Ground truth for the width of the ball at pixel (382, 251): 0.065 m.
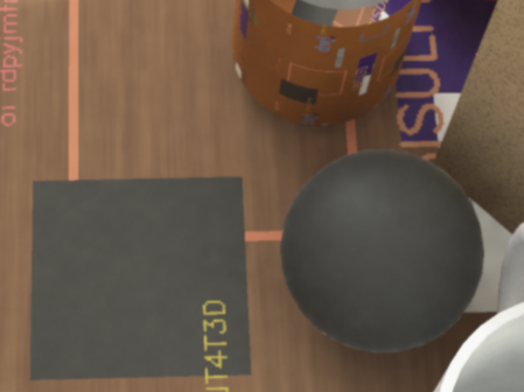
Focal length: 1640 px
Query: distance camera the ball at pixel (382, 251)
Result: 0.504 m.
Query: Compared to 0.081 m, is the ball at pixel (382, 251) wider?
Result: No.
